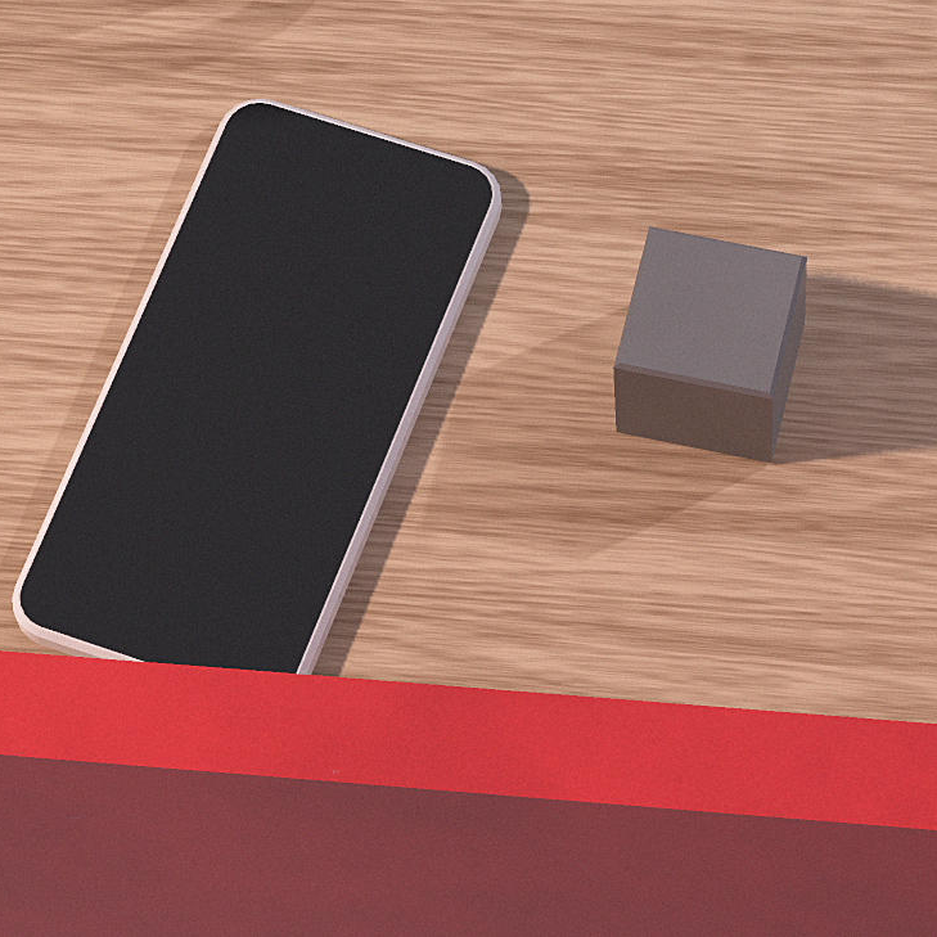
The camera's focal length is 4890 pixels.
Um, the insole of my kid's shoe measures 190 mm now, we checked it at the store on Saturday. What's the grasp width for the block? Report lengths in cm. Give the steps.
Depth ≈ 112.9 cm
Edges: (624, 326), (794, 360)
Size in the image = √((794 − 624)² + (360 − 326)²) = 173 px
True size = depth × size in the image ÷ focal length = 112.9 × 173 ÷ 4890 = 4.0 cm
